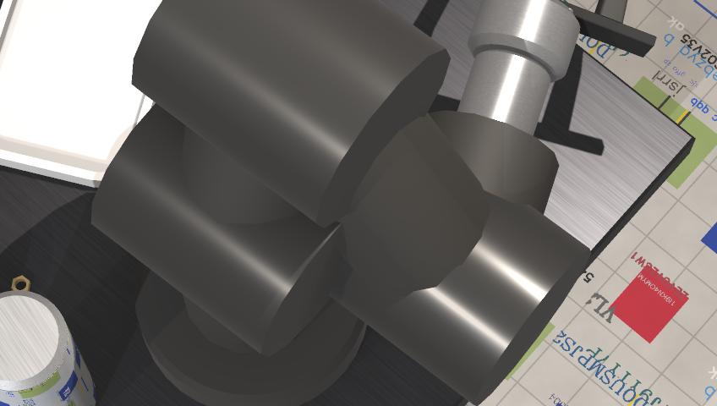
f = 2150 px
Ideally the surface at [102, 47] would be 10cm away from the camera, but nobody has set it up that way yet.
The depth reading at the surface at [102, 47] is 128cm.
